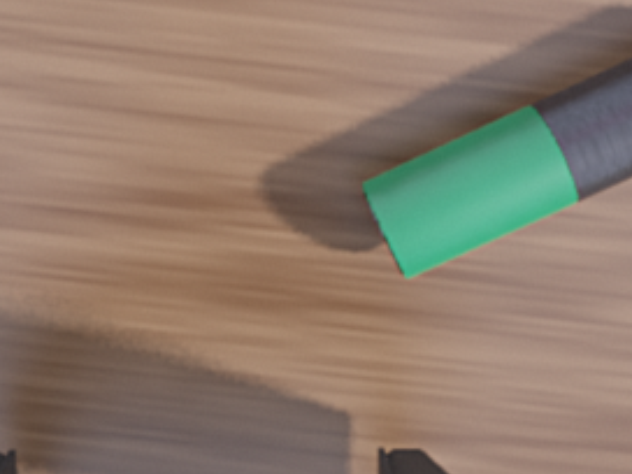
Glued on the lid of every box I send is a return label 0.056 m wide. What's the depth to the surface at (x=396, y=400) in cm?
15.1 cm

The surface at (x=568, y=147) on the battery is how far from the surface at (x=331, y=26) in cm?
3.5 cm

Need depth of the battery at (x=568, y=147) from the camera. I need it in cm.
12.8 cm

